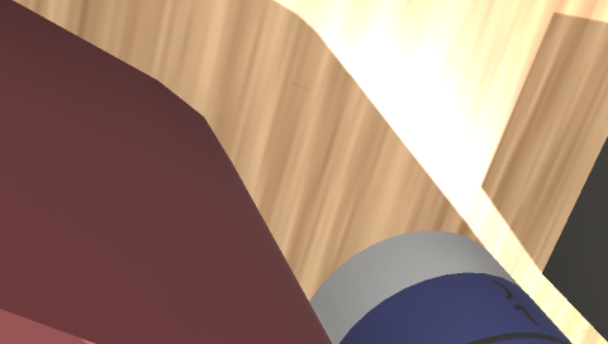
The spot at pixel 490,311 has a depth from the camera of 158 millimeters.
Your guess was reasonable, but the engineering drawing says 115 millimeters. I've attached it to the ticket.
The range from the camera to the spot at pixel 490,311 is 115 millimeters.
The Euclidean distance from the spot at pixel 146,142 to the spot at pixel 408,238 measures 56 millimeters.
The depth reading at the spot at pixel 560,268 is 139 millimeters.
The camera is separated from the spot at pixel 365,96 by 117 millimeters.
